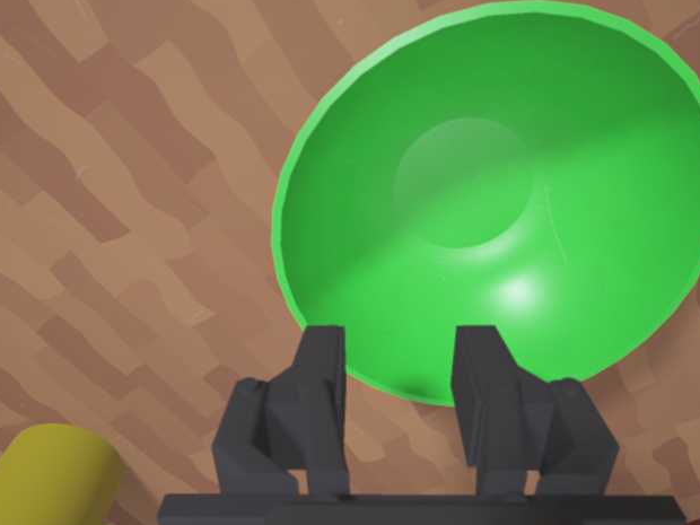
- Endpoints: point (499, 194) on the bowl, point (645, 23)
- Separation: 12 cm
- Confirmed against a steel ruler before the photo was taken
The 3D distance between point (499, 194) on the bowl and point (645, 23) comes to 12 cm.
